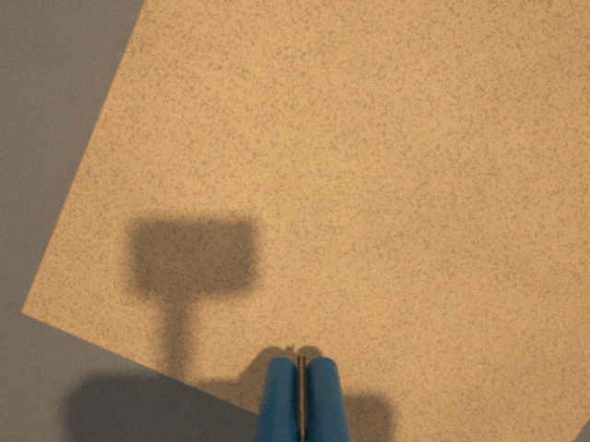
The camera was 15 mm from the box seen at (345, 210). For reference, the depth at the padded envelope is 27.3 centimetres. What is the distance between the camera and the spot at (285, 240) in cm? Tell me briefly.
I'd say 15.5 centimetres.

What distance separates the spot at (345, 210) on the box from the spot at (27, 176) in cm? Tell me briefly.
Roughly 15.9 centimetres in a straight line.

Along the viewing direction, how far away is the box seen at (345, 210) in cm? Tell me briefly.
15 mm can't be right. It looks like about 15.3 centimetres.

